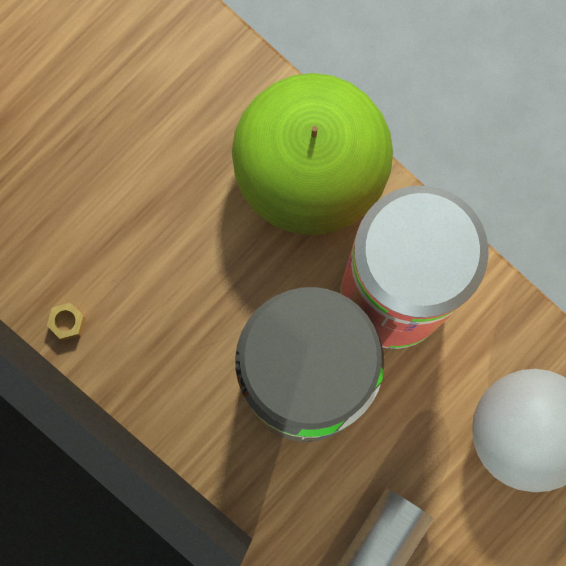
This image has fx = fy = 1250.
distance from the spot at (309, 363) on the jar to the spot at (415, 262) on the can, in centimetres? 5.7cm
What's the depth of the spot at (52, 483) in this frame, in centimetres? 60.5cm
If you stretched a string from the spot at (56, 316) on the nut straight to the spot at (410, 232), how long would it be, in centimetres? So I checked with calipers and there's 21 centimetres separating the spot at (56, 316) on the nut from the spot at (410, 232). 21cm
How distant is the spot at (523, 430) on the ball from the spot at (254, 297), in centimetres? 15.3cm
